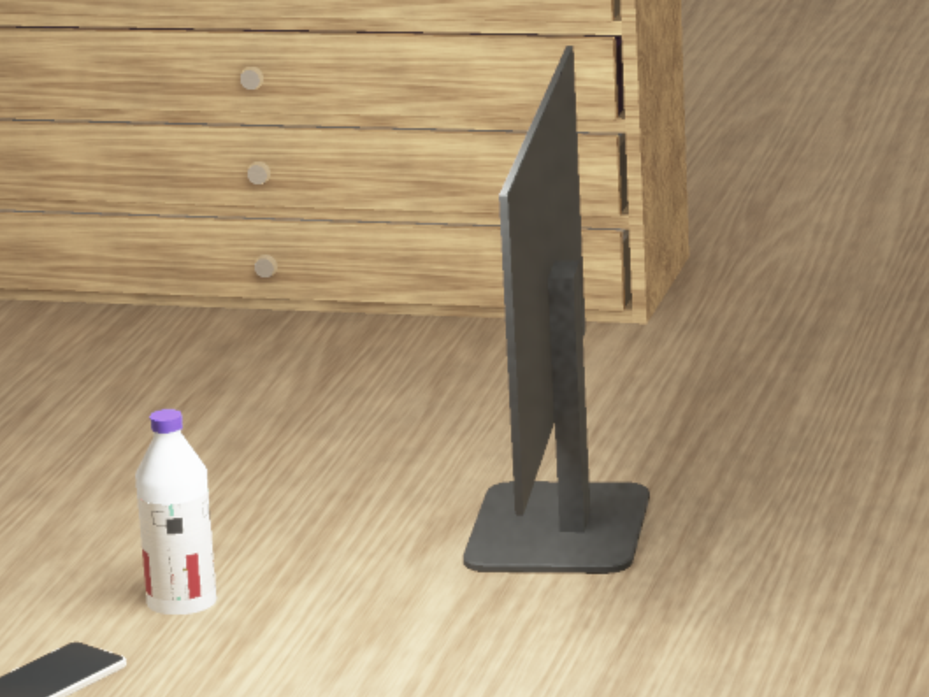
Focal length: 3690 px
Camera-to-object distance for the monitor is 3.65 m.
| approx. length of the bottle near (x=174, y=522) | 0.2 m |
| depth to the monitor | 3.65 m |
